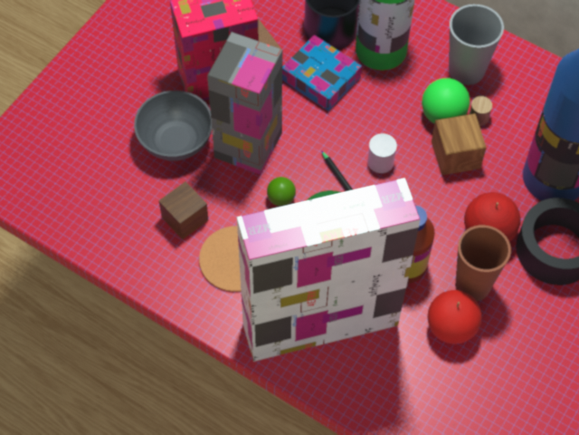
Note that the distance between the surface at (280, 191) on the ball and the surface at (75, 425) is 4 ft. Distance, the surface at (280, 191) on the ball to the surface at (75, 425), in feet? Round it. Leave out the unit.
4
